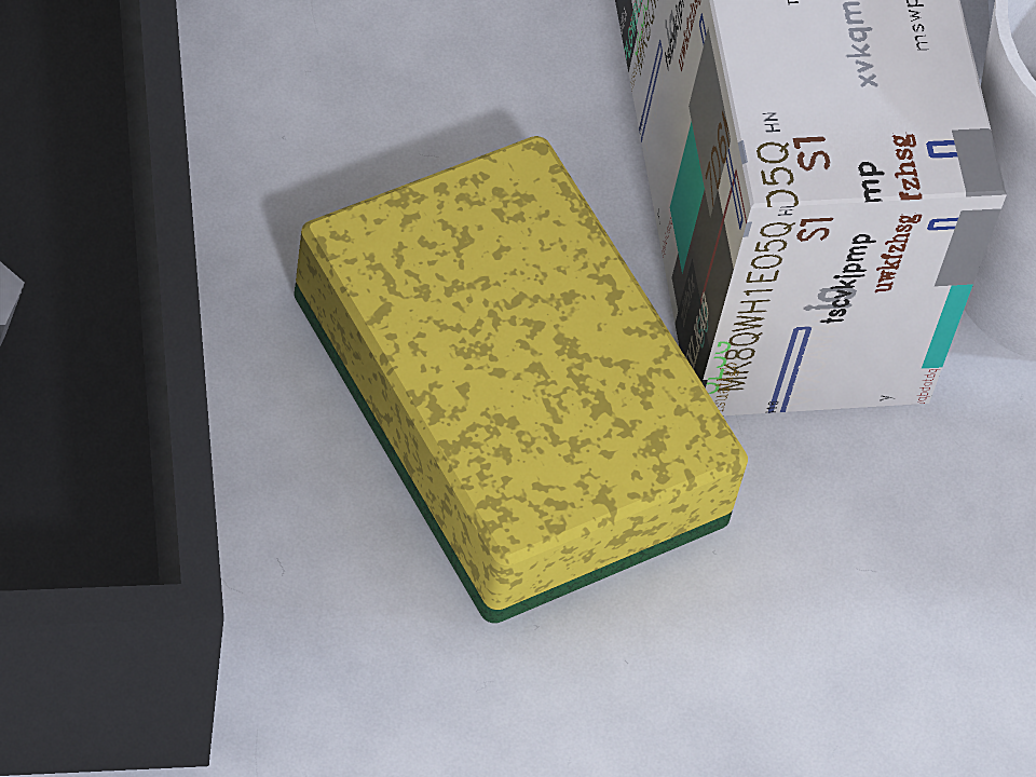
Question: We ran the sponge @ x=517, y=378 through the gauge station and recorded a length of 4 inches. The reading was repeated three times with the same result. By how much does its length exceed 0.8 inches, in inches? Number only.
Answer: 3.2

